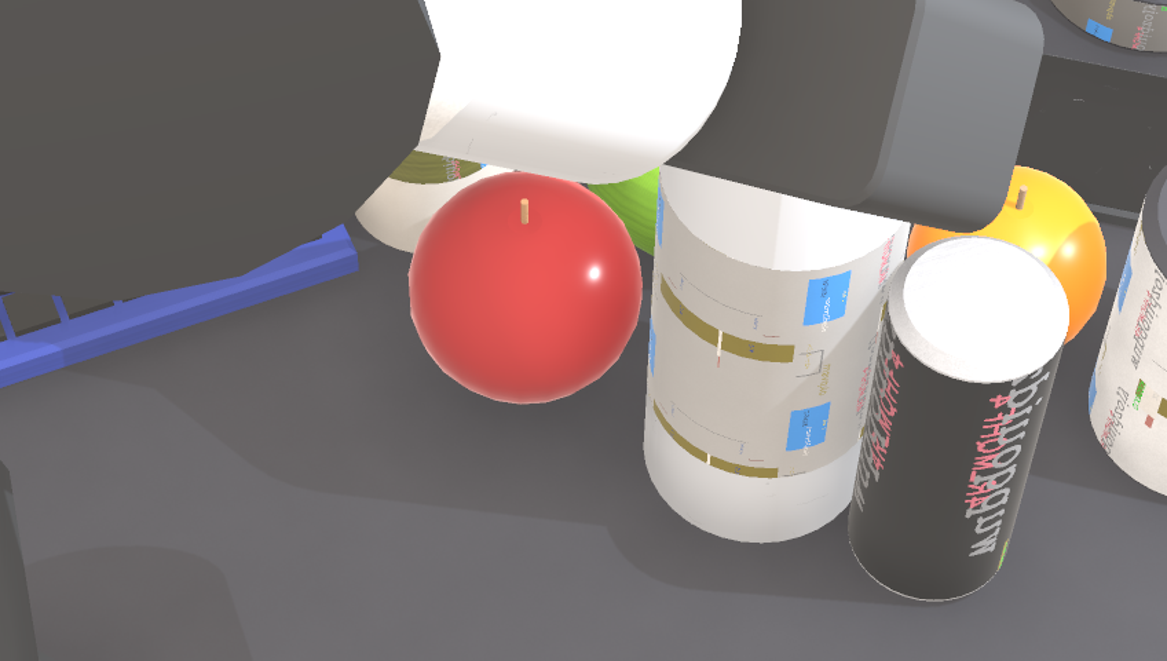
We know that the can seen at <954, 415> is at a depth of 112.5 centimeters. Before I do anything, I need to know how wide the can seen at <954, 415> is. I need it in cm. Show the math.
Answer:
Depth ~ 112.5 cm (your figure)
Opposite edges: (870, 395), (1036, 440)
Size in the image = sqrt((1036 - 870)**2 + (440 - 395)**2) = 172 px
Focal length ~ 2680 px
Physical size = depth * size in the image / focal length = 112.5 * 172 / 2680 = 7.2 cm
